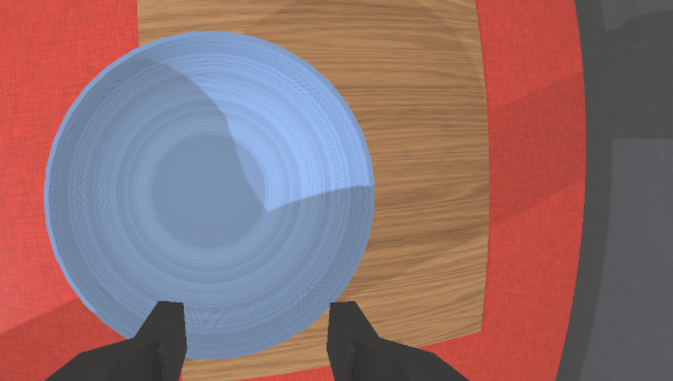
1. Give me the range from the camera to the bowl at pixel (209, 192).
271 mm
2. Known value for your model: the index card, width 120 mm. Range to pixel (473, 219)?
345 mm
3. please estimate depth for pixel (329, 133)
261 mm
